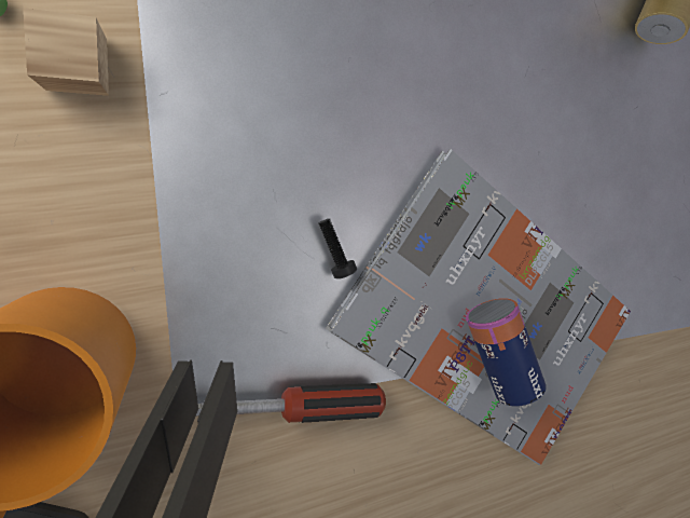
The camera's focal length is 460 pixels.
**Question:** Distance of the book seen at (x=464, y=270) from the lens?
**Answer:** approximately 29.8 centimeters

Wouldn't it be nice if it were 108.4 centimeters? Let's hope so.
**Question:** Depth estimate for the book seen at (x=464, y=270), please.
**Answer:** approximately 29.8 centimeters

